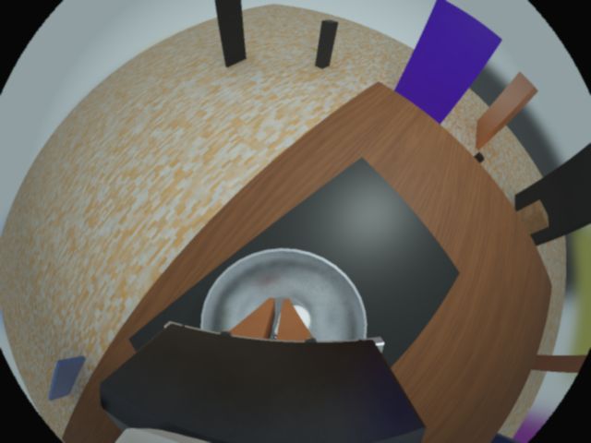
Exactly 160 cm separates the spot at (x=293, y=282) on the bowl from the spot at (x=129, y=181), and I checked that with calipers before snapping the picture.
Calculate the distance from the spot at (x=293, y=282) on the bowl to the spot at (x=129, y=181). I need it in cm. 160 cm
